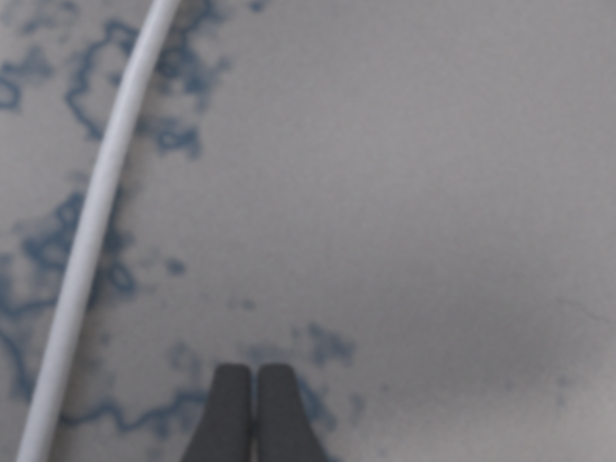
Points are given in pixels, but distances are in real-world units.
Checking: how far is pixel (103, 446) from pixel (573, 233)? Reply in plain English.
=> I'd say 2.8 in.
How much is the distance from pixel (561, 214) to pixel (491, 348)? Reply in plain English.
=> About 0.9 in, straight-line.
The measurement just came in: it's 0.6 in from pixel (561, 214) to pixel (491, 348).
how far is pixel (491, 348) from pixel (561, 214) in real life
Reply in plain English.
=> 0.6 in, as you mentioned.
